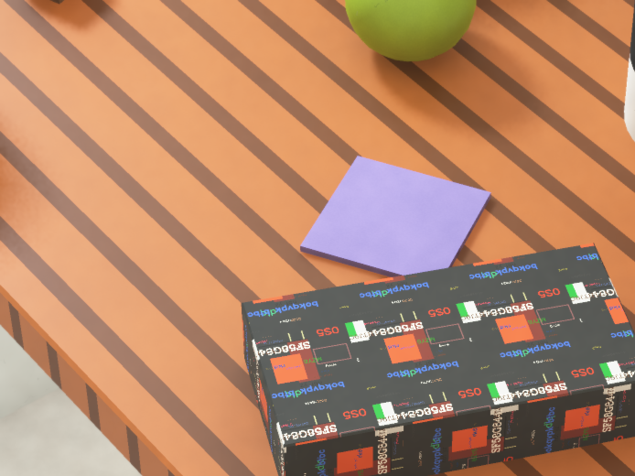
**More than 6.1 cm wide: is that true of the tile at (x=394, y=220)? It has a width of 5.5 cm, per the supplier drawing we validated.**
no

